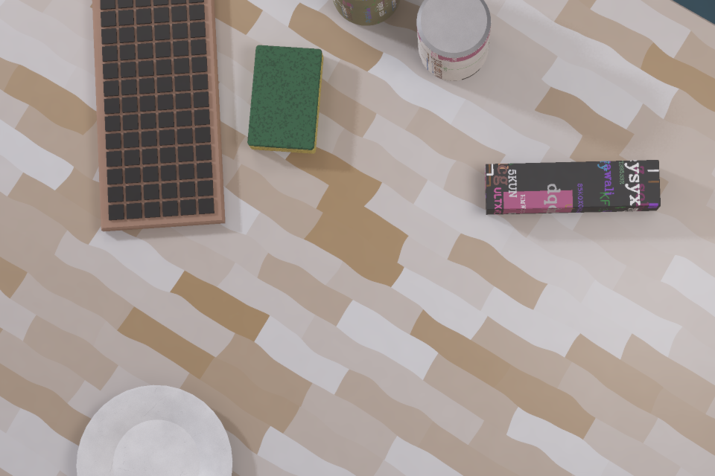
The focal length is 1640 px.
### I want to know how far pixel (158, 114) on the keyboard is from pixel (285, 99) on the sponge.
0.14 m.

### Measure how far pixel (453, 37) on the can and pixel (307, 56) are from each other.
0.17 m.

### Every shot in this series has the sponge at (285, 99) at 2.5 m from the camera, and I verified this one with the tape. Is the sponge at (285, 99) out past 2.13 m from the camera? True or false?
True.

